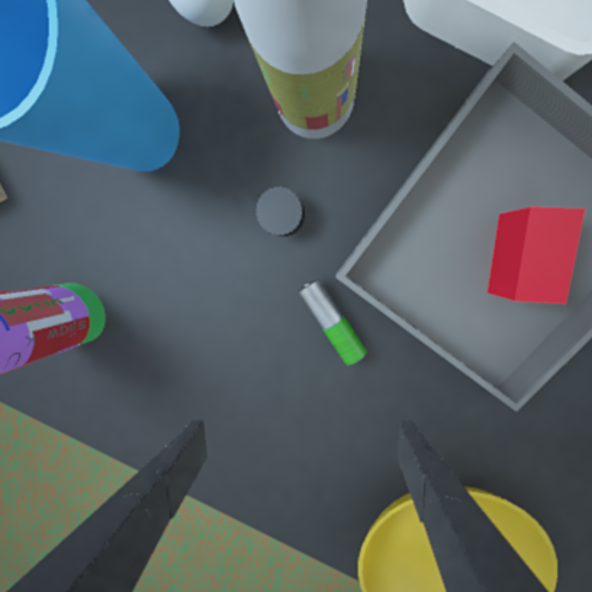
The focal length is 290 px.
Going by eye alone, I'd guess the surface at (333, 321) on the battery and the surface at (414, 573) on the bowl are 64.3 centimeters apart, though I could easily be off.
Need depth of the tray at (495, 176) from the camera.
18.5 centimeters
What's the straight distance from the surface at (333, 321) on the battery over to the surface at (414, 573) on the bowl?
23.8 centimeters
